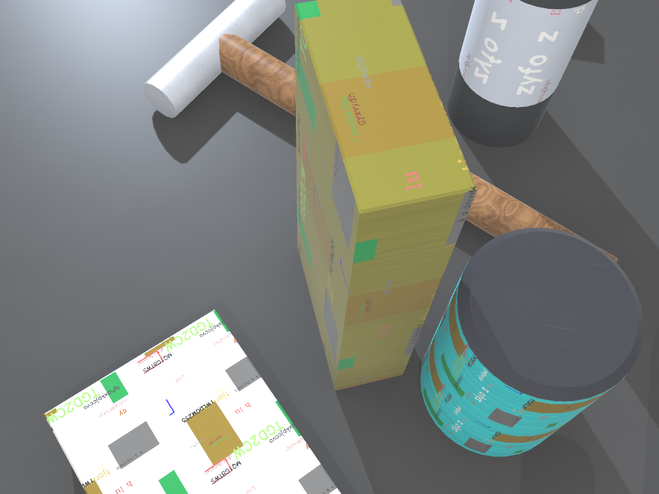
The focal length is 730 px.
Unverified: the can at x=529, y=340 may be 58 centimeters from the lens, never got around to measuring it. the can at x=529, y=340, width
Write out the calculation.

Distance from the camera ≈ 29.2 cm
Opposite edges: (466, 265), (579, 412)
Size in pixels = √((579 - 466)² + (412 - 265)²) = 185 px
Physical size = distance from the camera × size in pixels / focal length = 29.2 × 185 / 730 = 7.4 cm
